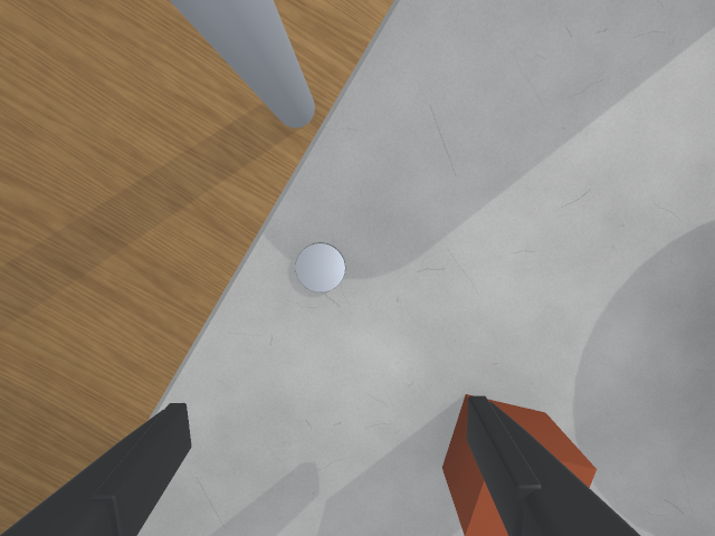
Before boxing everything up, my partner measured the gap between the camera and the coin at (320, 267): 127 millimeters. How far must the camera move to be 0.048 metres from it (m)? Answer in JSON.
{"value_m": 0.079}
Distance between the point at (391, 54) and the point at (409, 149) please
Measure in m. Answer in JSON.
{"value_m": 0.028}
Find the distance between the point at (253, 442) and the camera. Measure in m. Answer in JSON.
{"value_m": 0.139}
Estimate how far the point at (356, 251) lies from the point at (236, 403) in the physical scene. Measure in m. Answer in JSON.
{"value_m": 0.068}
